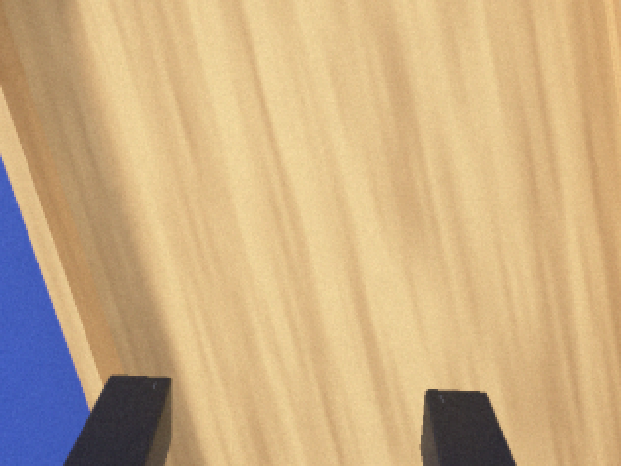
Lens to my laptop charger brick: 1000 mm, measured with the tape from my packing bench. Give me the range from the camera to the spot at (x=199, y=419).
265 mm

